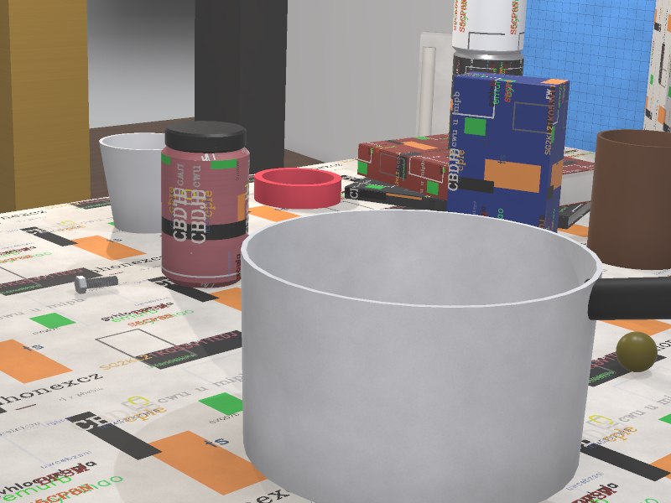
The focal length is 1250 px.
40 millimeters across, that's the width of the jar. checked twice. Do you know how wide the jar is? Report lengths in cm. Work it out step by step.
True span ≈ 4.0 cm (given)
There's nothing to calculate: the width is 4.0 cm.
